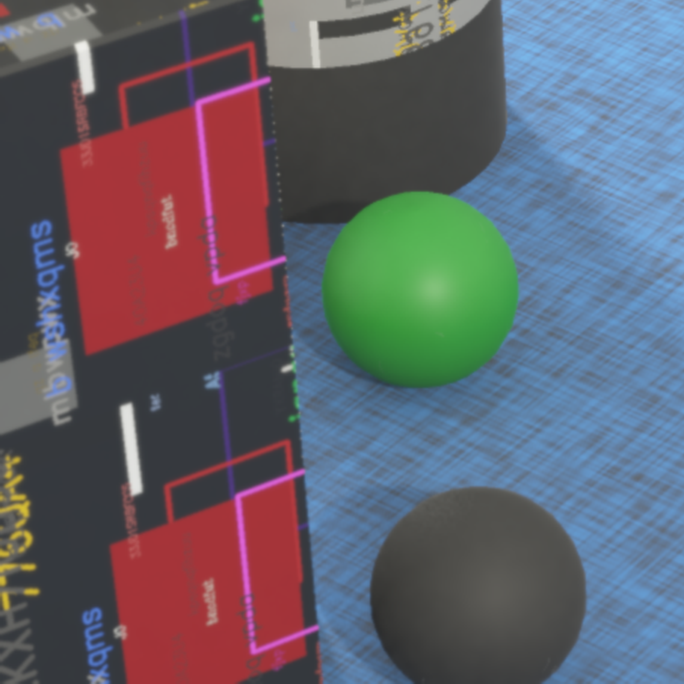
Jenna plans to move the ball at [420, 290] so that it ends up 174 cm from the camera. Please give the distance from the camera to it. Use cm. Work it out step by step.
Real span ≈ 3.9 cm
Opposite edges: (322, 289), (517, 289)
Span in pixels = 517 - 322 = 195 px
Focal length ≈ 4040 px
Depth = focal length · real span / span in pixels = 4040 · 3.9 / 195 = 80.8 cm
